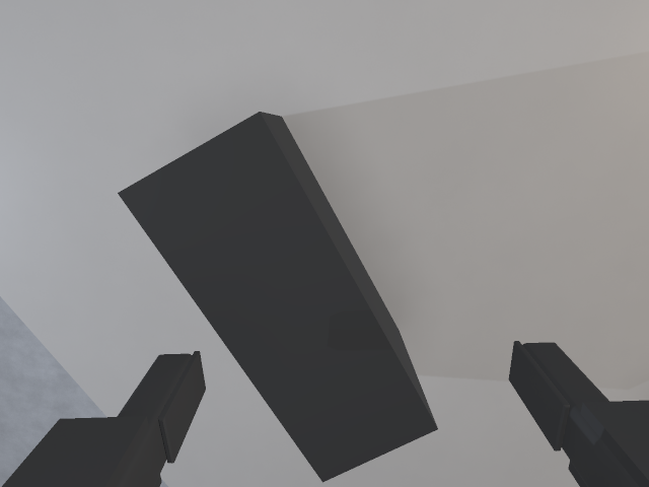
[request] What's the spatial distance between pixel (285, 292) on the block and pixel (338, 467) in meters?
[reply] 0.088 metres.
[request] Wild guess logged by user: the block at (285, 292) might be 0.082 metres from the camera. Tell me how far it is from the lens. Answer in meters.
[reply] 0.155 metres.
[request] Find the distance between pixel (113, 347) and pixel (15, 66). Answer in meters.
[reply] 0.167 metres.
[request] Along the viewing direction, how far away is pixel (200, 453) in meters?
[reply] 0.284 metres.
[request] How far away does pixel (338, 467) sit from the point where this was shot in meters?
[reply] 0.18 metres.
